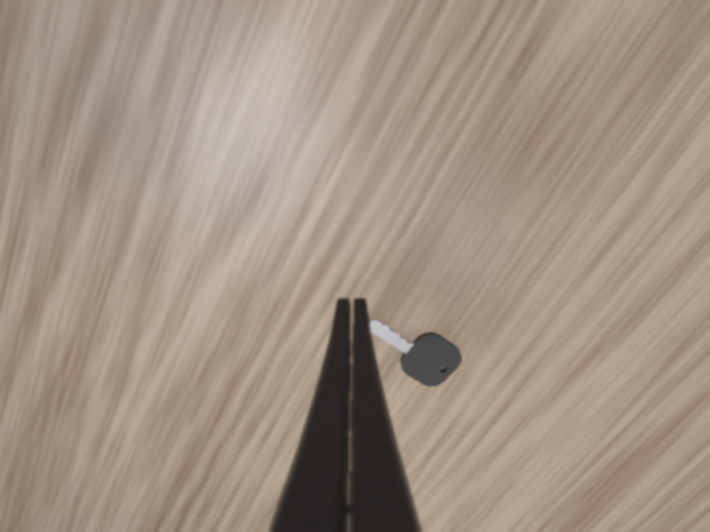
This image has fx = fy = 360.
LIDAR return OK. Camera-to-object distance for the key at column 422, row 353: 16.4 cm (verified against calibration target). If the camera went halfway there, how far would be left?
8.2 cm.

